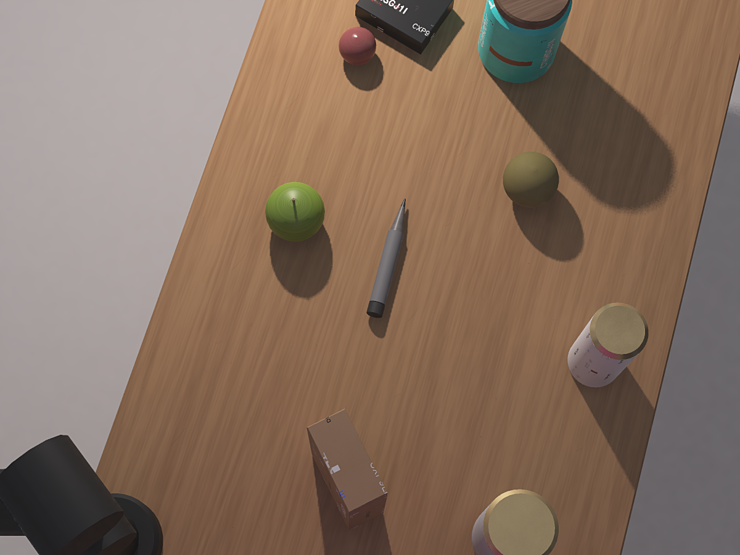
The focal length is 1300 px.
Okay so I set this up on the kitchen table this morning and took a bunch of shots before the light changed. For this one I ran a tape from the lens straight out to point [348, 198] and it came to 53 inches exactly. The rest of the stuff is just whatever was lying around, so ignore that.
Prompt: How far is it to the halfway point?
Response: 26.5 inches

